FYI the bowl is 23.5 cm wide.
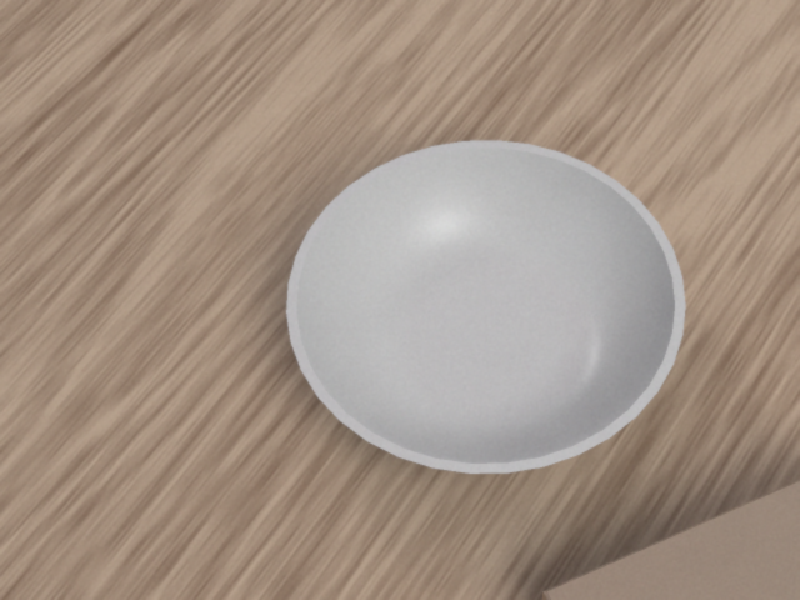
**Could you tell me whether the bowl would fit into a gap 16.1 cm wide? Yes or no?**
No.

